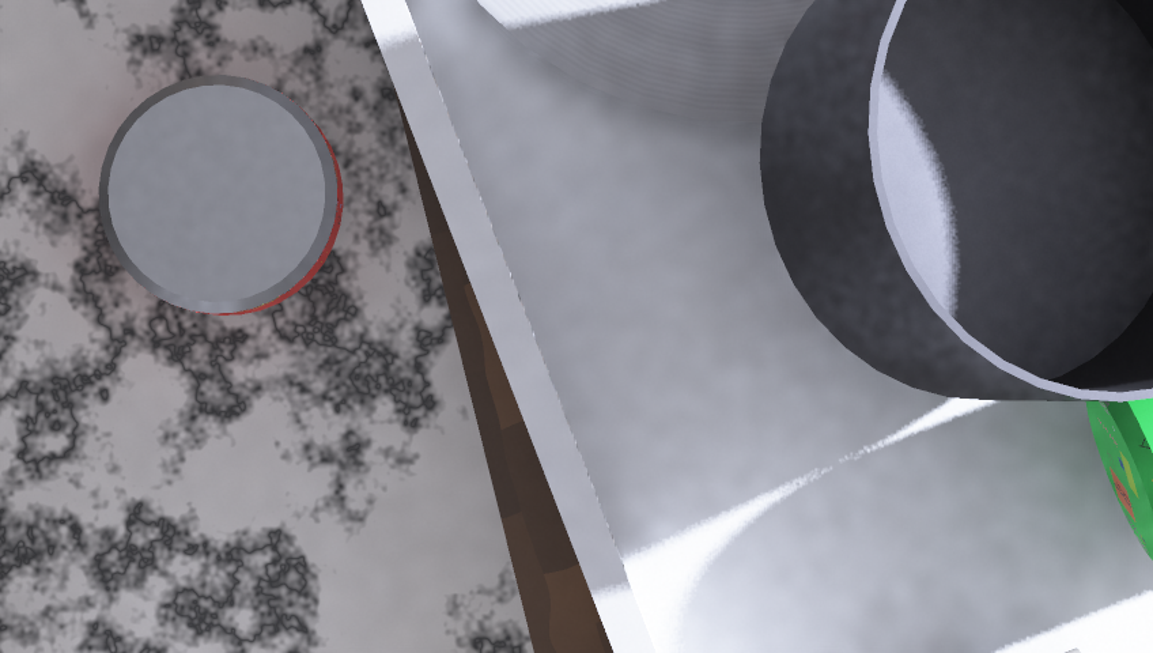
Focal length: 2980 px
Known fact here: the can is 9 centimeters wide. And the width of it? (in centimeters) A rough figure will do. 9 centimeters
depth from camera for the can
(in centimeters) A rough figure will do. 110 centimeters
